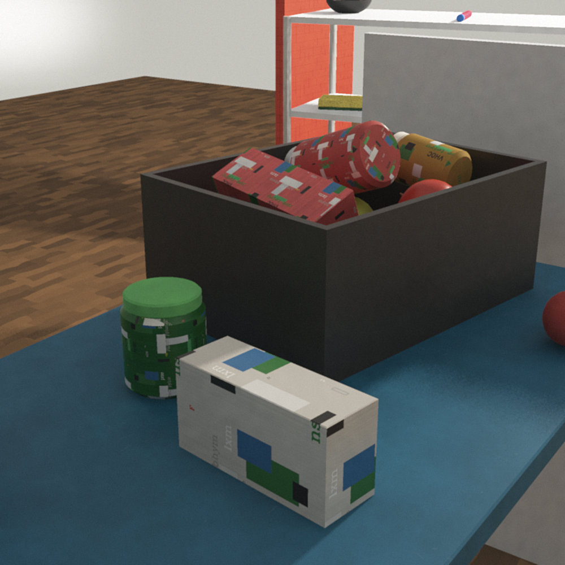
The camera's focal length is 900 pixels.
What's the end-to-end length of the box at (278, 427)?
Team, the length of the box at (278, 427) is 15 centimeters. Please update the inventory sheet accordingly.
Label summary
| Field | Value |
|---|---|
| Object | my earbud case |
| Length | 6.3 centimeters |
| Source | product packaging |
15 centimeters.
